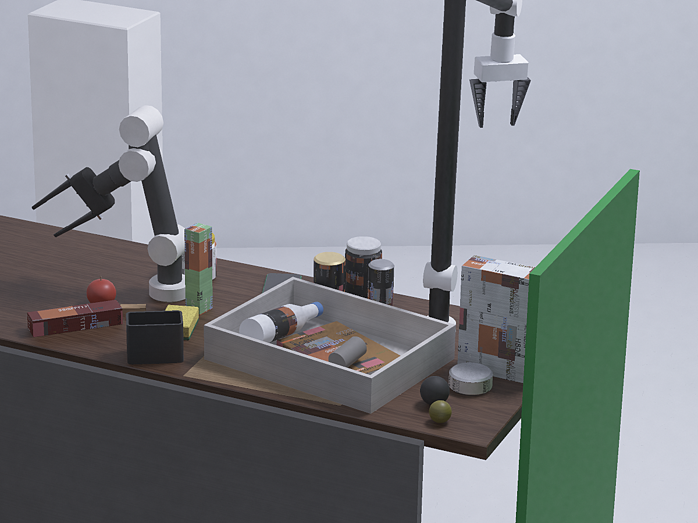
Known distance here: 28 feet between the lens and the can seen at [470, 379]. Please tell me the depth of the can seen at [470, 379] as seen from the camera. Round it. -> 28 feet.
